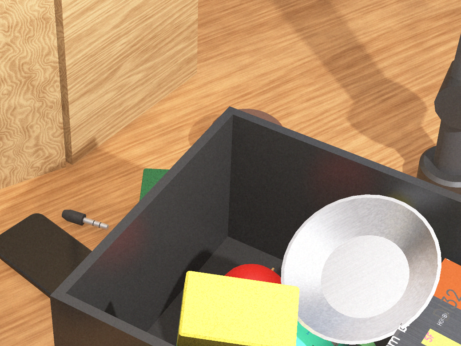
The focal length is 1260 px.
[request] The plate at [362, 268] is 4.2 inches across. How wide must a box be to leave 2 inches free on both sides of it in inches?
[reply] That would be 8.2 inches.
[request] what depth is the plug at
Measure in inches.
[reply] Measured from the camera, the plug is 43.6 inches away.
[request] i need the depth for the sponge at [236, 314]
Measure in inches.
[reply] The z-distance from the camera to the sponge at [236, 314] is 33.9 inches.
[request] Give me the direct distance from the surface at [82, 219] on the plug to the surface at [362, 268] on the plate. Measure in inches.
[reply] In the real scene, the surface at [82, 219] on the plug and the surface at [362, 268] on the plate are separated by 11.6 inches, point to point.
